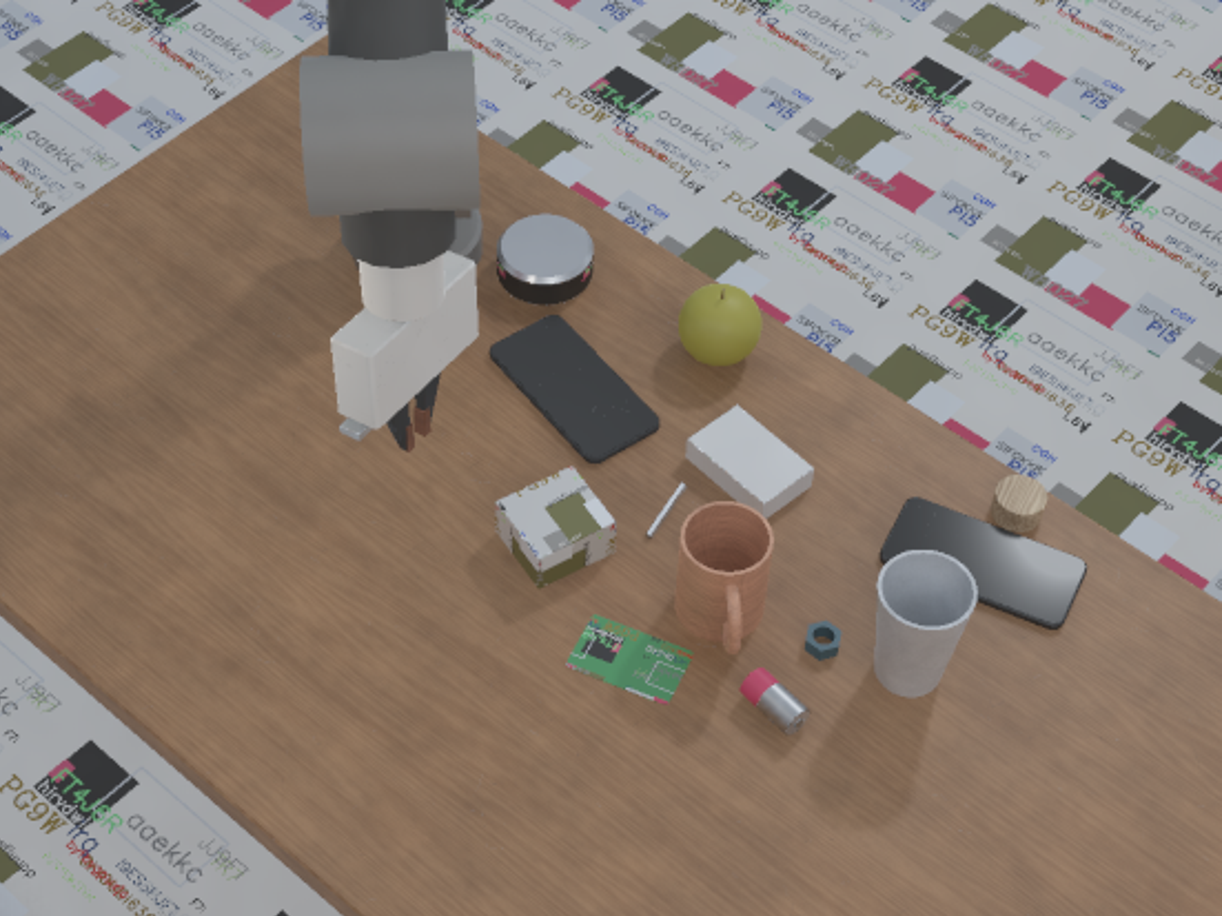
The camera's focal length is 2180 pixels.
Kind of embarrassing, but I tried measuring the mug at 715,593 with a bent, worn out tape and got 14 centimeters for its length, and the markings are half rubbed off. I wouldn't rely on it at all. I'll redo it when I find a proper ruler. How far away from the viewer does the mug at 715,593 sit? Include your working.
Physical span ≈ 10.8 cm
Endpoints: (712, 639), (732, 501)
Apparent span = √((732 − 712)² + (639 − 501)²) = 139 px
Depth = focal length × physical span ÷ apparent span = 2180 × 10.8 ÷ 139 = 169.4 cm
